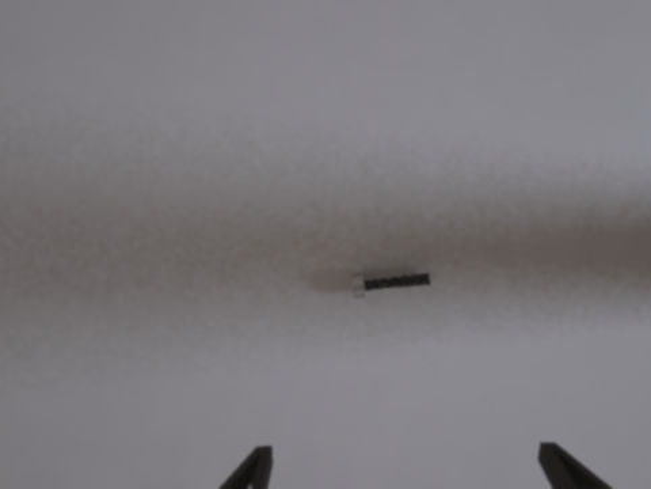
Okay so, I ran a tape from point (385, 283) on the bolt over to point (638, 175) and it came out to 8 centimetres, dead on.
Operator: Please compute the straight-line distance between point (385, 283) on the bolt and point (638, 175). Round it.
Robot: 8 centimetres
